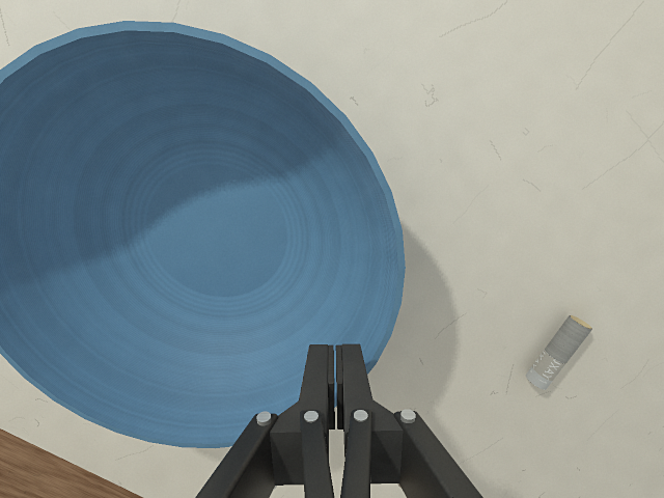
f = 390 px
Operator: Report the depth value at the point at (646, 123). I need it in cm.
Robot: 20.5 cm
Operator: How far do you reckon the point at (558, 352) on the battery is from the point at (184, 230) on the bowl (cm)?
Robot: 24 cm
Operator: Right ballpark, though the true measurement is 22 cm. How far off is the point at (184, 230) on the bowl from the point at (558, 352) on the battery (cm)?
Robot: 22 cm
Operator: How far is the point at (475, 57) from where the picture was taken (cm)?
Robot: 17.8 cm
